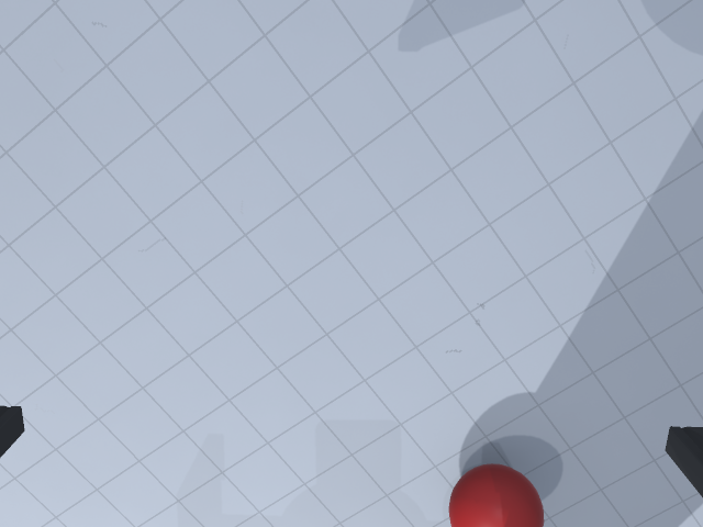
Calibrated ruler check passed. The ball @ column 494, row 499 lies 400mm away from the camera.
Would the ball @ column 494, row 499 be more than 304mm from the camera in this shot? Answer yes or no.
yes
